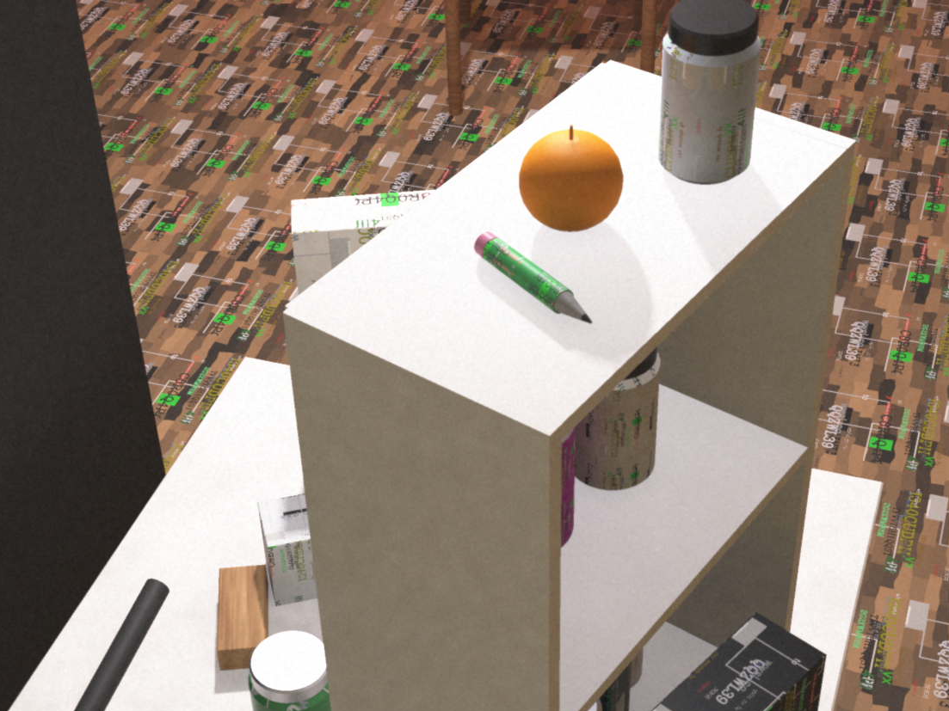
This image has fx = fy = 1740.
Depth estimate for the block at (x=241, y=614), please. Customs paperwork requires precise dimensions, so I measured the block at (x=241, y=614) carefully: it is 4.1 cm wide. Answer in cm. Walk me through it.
Physical size ≈ 4.1 cm (your figure)
Opposite edges: (218, 617), (268, 617)
Apparent size = 268 - 218 = 50 px
Distance from the camera = focal length × physical size / apparent size = 1740 × 4.1 / 50 = 142.7 cm
